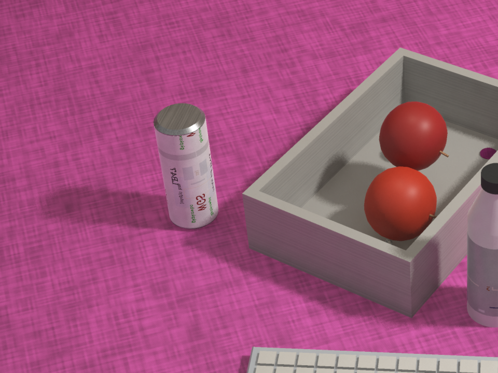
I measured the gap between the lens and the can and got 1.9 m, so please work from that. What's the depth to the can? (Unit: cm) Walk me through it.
Distance from the camera ≈ 190.0 cm, as given
There's nothing to calculate: the depth is 190.0 cm.
